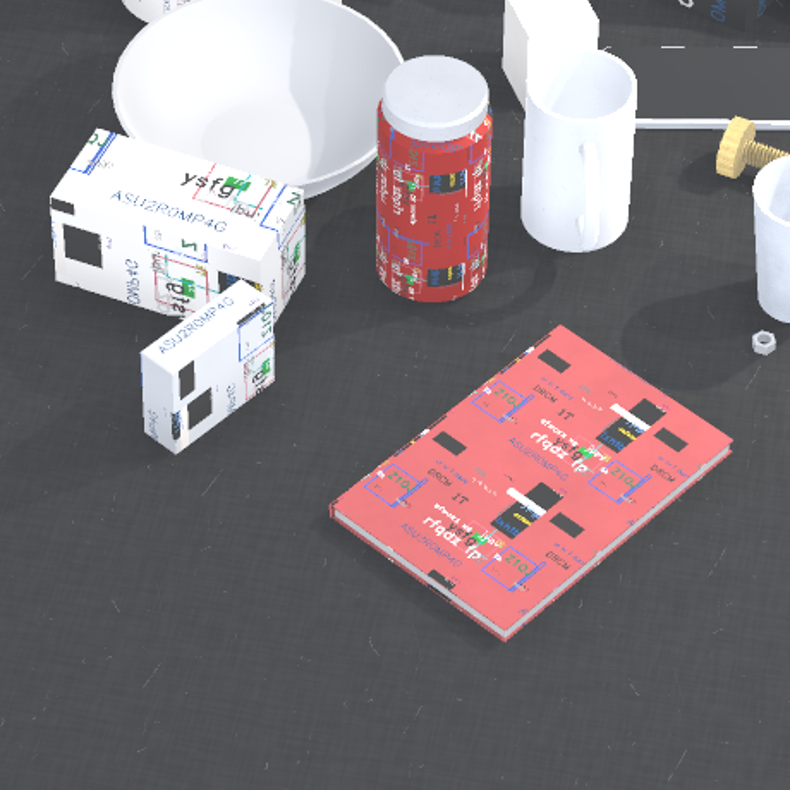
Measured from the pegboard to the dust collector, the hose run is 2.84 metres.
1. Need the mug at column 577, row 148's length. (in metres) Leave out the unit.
0.13
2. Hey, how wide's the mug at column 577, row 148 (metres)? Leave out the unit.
0.07
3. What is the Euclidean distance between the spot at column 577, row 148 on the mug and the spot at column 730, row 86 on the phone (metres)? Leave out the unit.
0.2
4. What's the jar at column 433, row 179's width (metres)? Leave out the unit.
0.07
